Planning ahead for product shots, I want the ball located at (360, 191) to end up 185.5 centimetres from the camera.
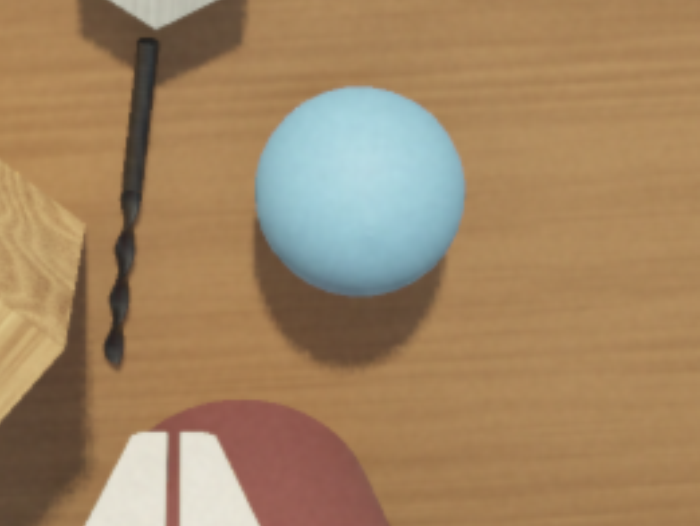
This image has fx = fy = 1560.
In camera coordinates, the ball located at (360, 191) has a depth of 27.9 centimetres.
